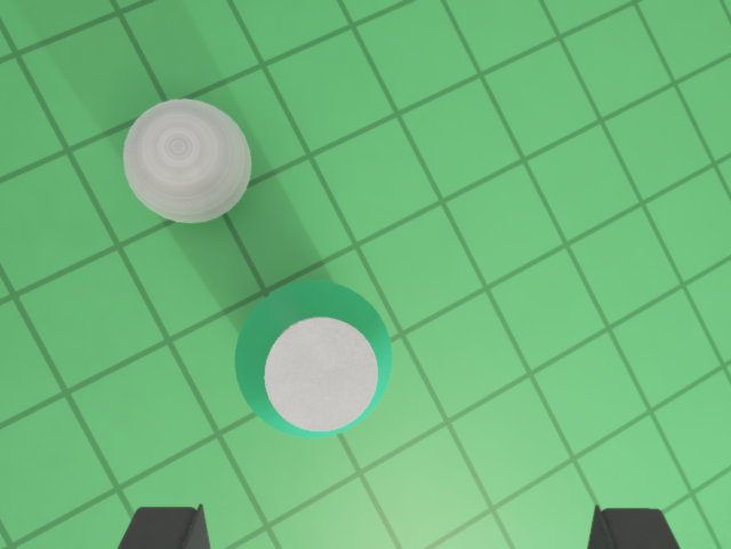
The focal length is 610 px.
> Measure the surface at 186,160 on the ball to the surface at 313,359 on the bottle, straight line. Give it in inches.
5.4 inches
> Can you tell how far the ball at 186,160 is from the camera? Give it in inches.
10.3 inches
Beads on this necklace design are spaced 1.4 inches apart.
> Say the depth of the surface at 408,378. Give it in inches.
12.8 inches
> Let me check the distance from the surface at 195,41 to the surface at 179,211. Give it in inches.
4.1 inches
